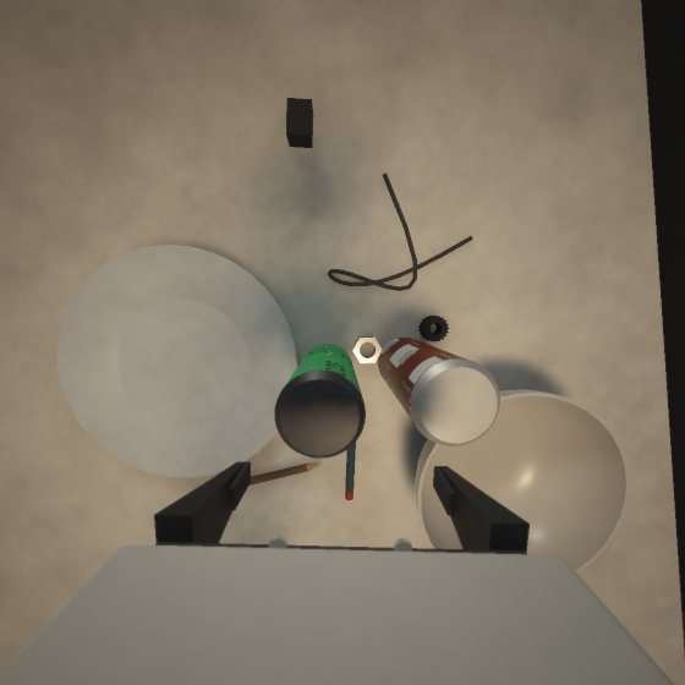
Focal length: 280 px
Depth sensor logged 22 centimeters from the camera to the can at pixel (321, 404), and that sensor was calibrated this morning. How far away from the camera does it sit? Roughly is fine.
The camera is 22 centimeters from the can at pixel (321, 404).
